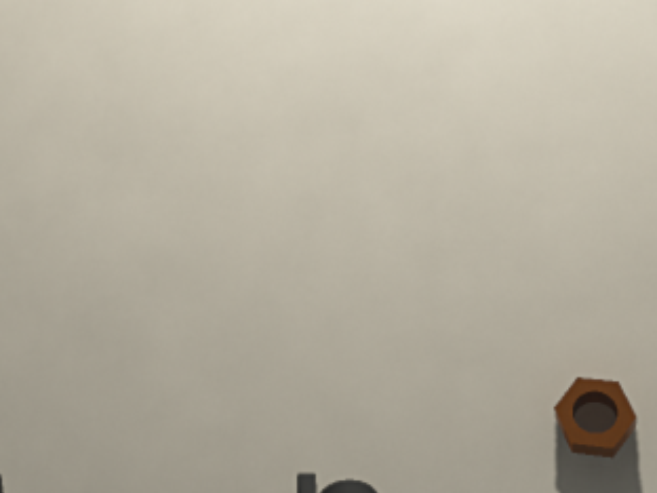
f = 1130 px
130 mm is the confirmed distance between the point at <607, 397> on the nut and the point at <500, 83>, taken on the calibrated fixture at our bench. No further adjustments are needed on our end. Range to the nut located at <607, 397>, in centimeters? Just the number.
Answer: 35.9
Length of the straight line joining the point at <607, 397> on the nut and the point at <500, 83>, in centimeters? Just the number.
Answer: 13
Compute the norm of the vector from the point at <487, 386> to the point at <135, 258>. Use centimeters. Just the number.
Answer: 14.2
